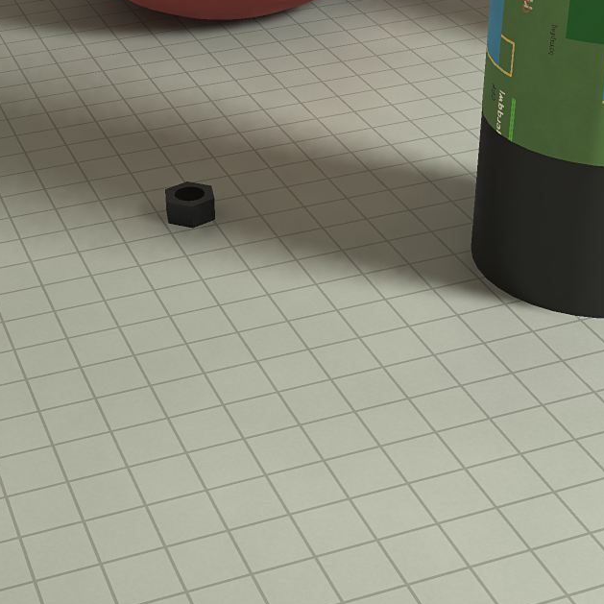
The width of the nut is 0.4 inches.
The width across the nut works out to 0.4 inches.
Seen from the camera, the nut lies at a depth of 11.2 inches.
